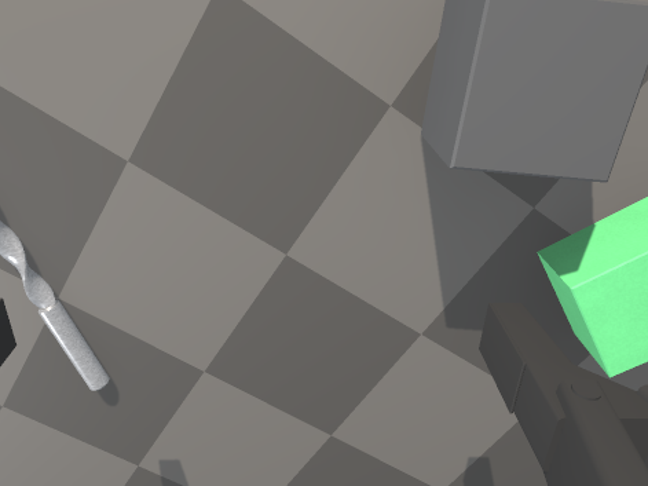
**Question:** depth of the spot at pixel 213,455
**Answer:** 20cm

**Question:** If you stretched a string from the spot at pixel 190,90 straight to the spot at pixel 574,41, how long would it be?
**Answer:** 9cm

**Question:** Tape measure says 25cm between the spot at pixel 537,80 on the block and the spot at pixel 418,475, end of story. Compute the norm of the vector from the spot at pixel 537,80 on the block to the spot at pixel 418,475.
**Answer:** 25cm

